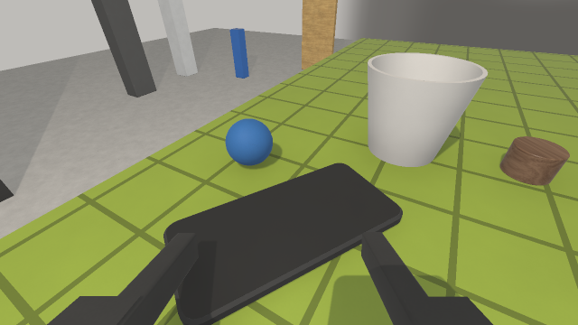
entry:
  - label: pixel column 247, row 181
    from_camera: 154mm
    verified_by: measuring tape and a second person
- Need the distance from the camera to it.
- Depth: 154mm.
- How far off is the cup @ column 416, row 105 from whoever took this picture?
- That's 133mm.
